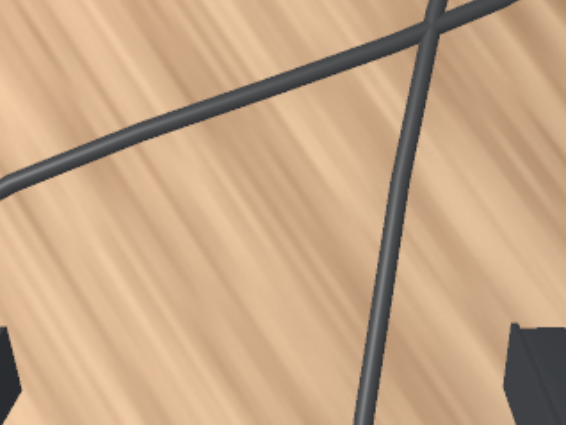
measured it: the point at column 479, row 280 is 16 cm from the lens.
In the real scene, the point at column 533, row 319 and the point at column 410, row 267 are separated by 3 cm, point to point.
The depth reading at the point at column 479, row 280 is 16 cm.
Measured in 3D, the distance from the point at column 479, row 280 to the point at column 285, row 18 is 8 cm.
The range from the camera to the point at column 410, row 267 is 16 cm.
